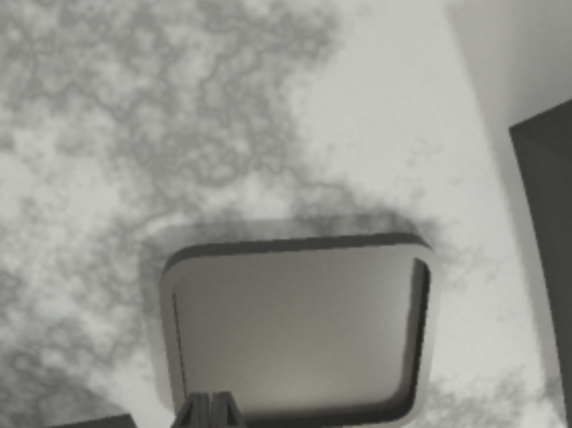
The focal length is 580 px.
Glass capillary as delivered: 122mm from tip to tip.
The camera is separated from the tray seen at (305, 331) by 273mm.
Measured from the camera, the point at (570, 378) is 291mm away.
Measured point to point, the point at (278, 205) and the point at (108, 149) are 76mm apart.
